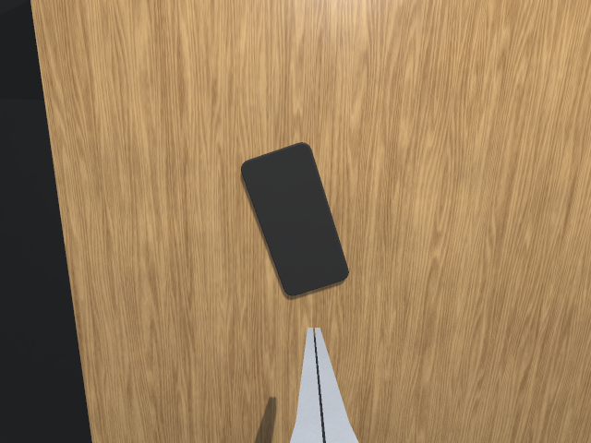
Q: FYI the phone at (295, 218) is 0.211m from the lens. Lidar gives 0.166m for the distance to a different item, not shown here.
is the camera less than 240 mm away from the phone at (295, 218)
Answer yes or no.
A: Yes.
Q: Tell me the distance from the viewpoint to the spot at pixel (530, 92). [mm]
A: Depth: 203 mm.
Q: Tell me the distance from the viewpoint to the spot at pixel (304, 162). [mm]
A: 203 mm from the camera.
